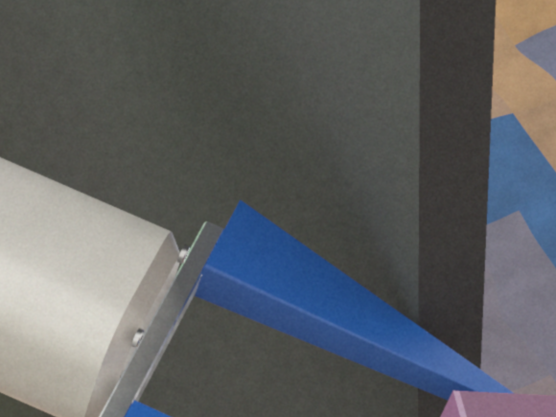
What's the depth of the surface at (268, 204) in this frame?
About 71.3 centimetres.

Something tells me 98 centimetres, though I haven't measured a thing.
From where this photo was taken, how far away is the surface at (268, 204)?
The camera is 71.3 centimetres from the surface at (268, 204).

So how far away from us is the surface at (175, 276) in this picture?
Looks like 59.7 centimetres.

